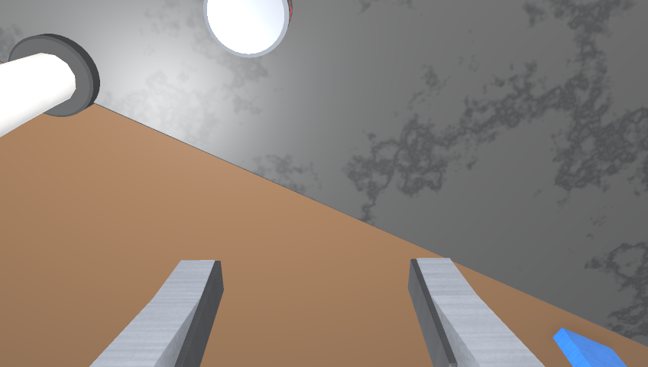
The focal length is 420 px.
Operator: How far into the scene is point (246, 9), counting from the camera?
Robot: 35.9 centimeters
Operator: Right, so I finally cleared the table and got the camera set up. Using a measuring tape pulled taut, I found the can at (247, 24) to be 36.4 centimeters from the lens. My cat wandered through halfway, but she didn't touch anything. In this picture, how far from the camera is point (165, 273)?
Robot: 147.7 centimeters
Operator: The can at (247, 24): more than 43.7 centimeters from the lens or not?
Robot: nope
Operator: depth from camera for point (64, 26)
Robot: 46 centimeters
